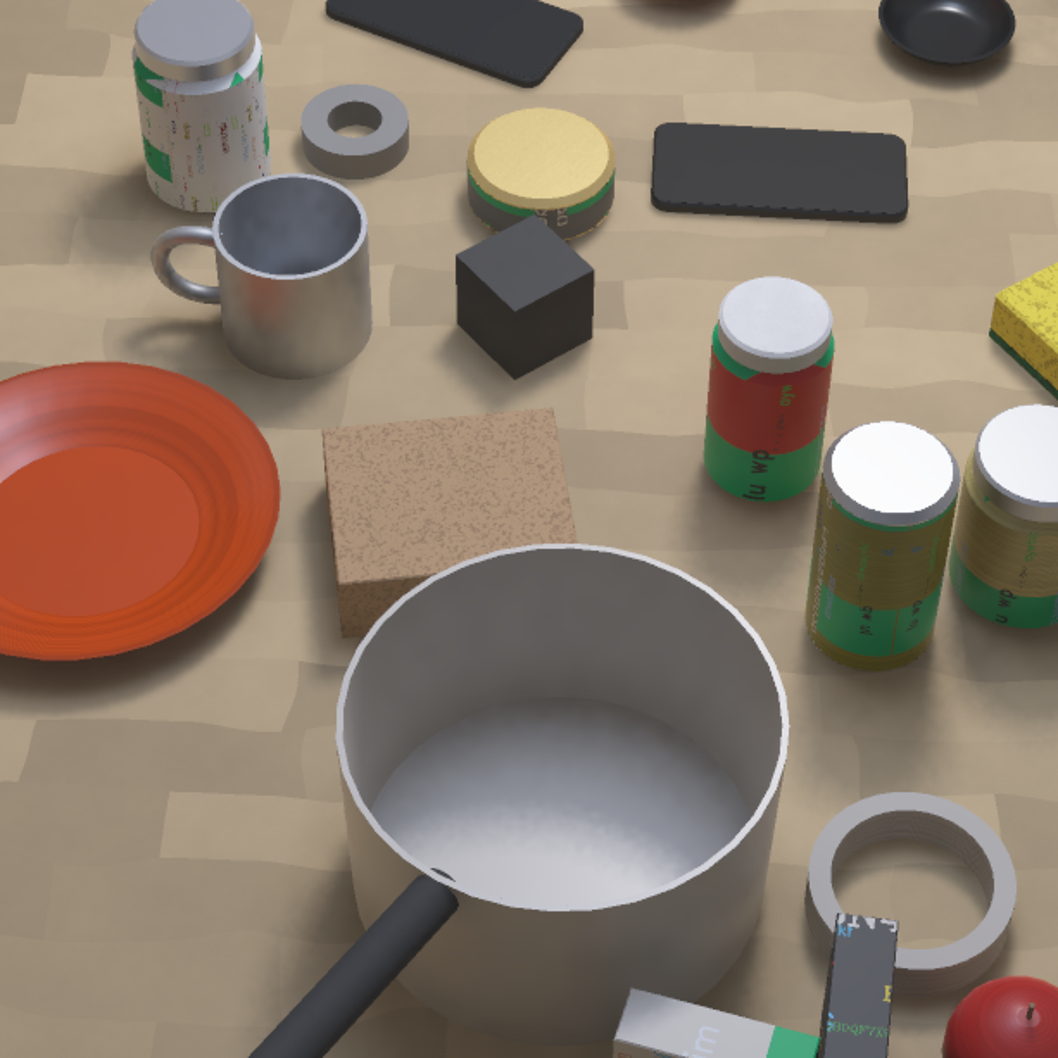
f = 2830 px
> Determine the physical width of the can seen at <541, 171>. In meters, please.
0.08 m wide.
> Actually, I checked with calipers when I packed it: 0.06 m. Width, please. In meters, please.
0.06 m wide.
